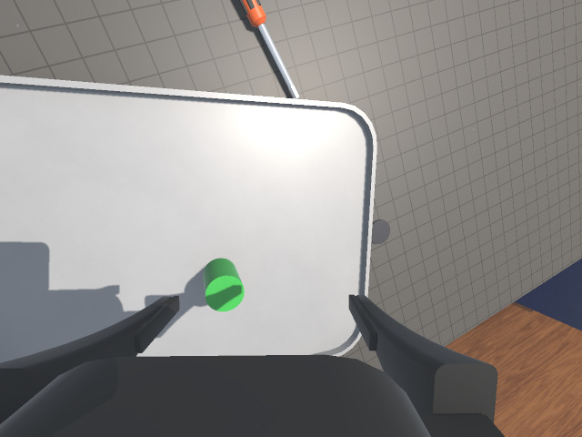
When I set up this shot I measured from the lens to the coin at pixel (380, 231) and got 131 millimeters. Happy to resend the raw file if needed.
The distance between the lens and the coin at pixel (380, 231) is 131 millimeters.
